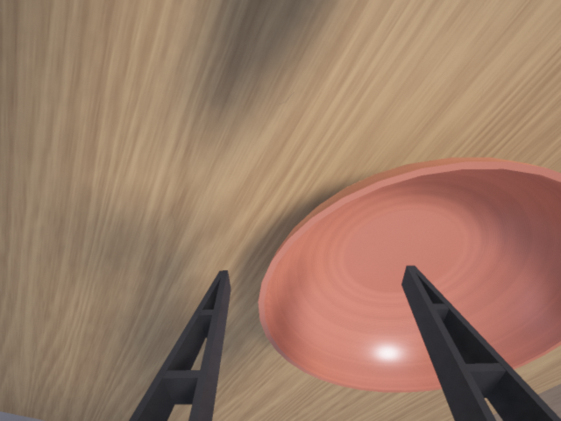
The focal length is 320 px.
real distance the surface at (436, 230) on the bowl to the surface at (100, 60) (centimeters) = 20
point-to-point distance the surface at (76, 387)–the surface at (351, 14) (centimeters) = 40
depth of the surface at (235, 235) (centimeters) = 20
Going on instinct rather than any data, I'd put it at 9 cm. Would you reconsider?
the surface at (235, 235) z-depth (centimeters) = 20
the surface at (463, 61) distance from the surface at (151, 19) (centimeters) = 14
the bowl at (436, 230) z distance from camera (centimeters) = 19
